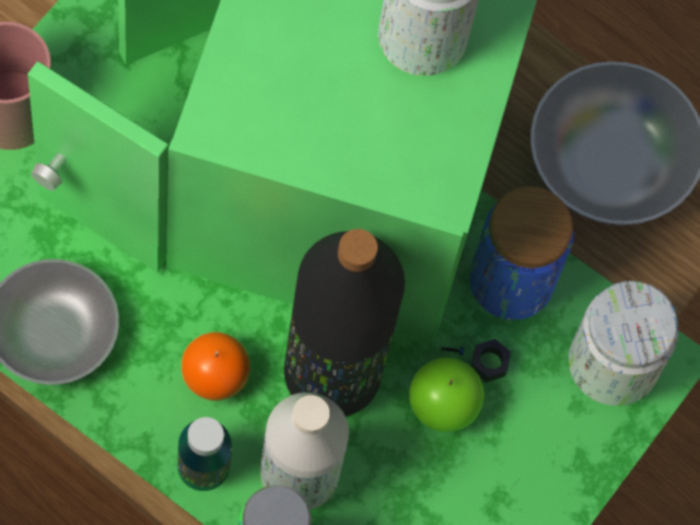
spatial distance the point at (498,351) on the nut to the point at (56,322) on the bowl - 0.4 m
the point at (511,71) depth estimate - 2.24 m
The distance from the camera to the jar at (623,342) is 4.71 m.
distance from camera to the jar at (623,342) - 4.71 m
